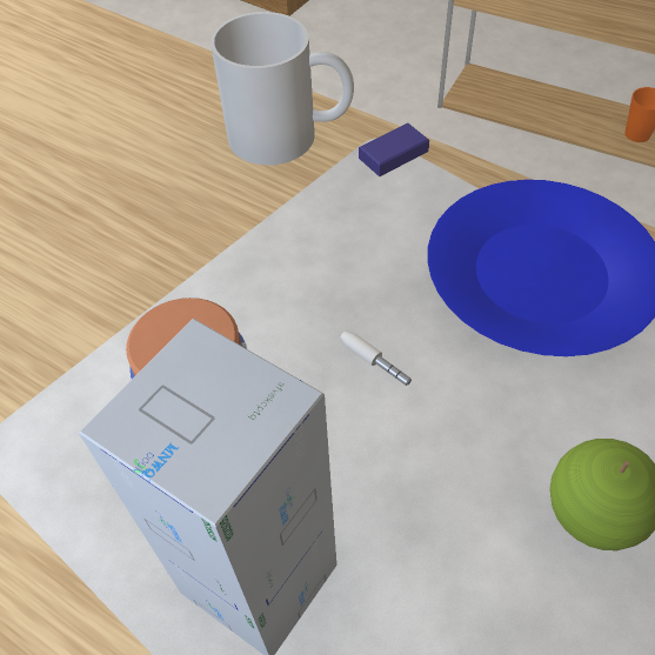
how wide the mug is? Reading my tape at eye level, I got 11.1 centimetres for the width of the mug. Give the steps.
True span ≈ 11.1 cm, as given
So the width is 11.1 cm.
